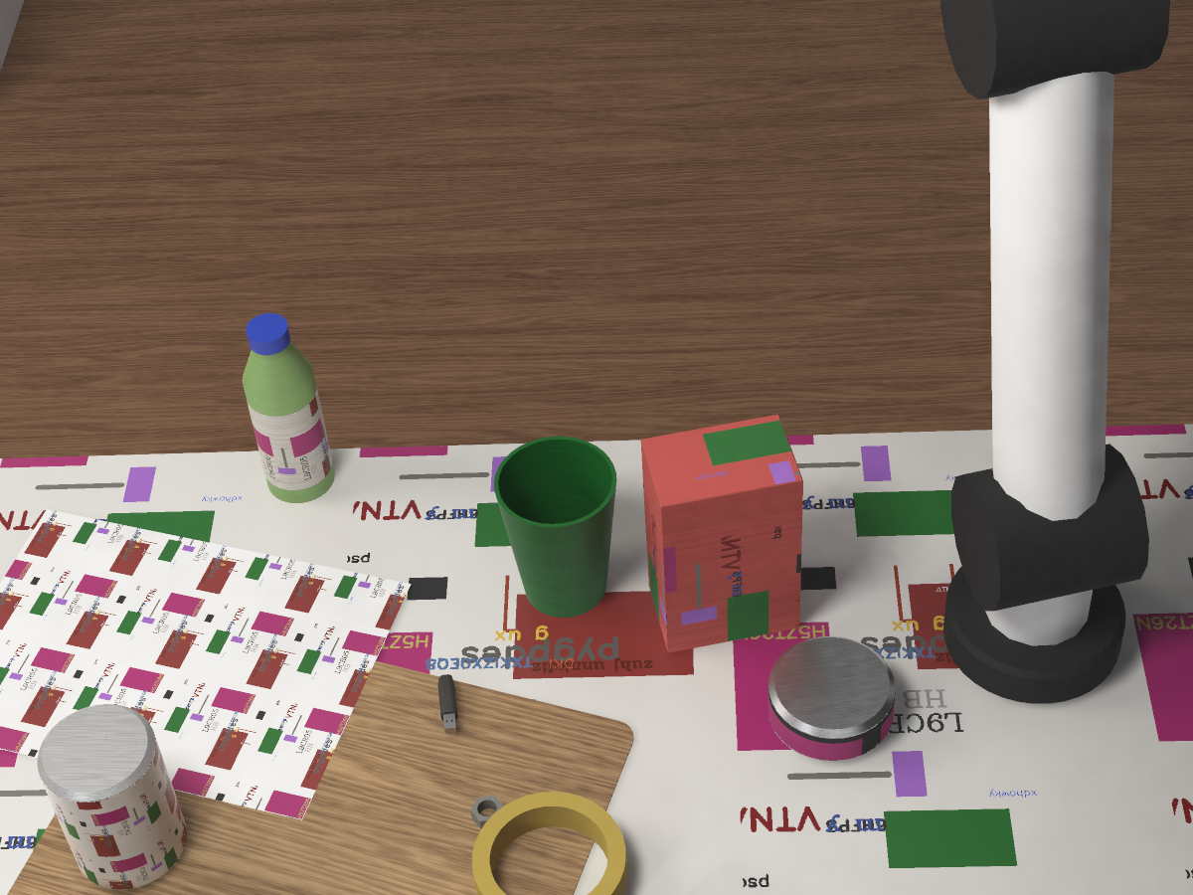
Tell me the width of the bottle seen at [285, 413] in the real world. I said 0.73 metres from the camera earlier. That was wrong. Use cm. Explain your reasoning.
Depth ≈ 155.9 cm
Endpoints: (250, 415), (319, 400)
Span in the image = sqrt((319 - 250)^2 + (415 - 400)^2) = 71 px
Focal length ≈ 2130 px
True span = depth * span in the image / focal length = 155.9 * 71 / 2130 = 5.2 cm
